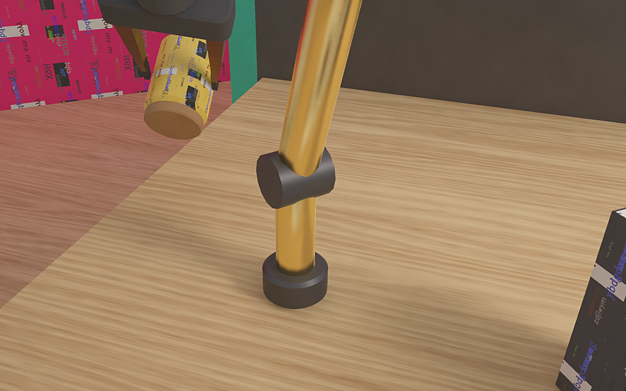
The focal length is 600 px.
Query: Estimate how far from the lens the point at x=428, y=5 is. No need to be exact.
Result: Maybe 1.05 meters.
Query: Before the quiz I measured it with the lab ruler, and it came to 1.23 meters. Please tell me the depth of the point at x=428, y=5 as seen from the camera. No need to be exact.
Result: Using the given value, 1.23 meters.
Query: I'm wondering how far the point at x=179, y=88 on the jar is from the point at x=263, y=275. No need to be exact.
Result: 0.33 meters
